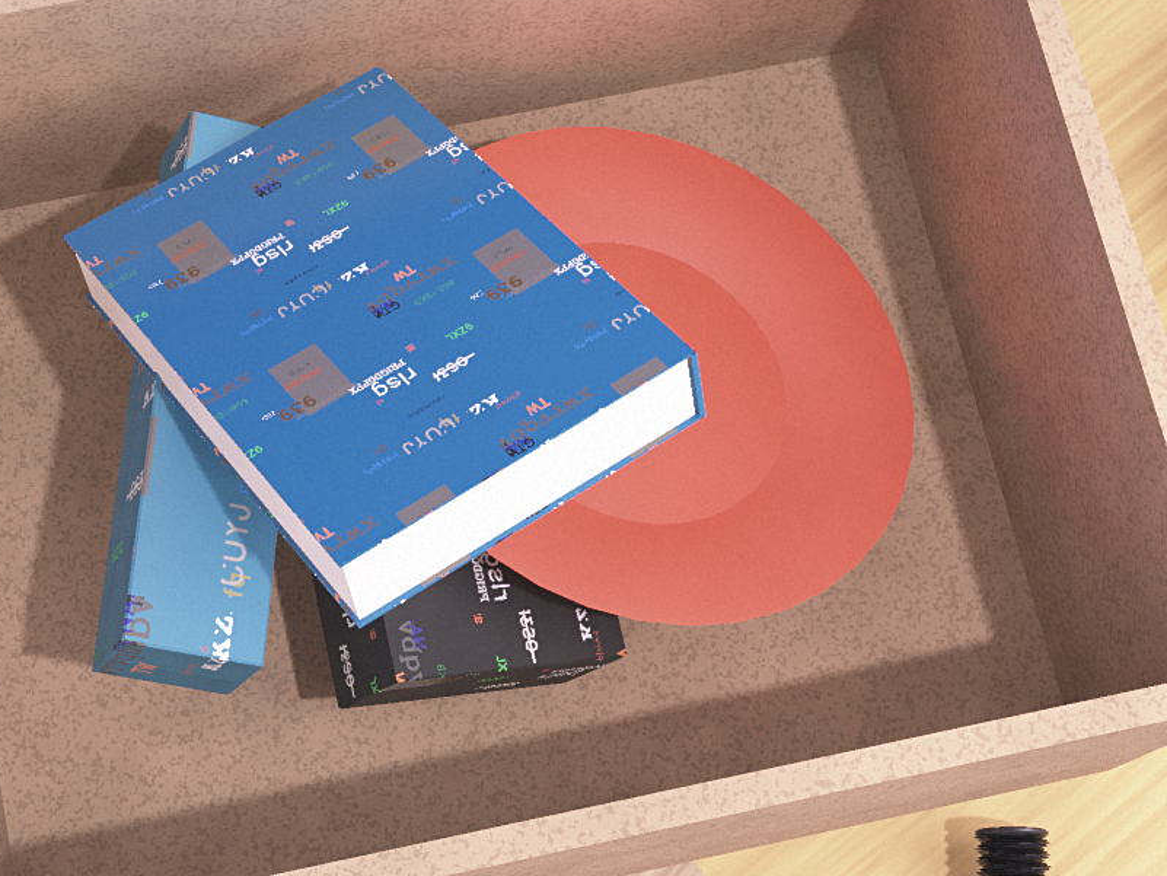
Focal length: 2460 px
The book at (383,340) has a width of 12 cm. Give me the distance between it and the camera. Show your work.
Physical size ≈ 12.0 cm (from the question)
Opposite edges: (222, 460), (531, 204)
Apparent size = √((531 - 222)² + (460 - 204)²) = 401 px
Distance from the camera = focal length · physical size / apparent size = 2460 · 12.0 / 401 = 73.6 cm
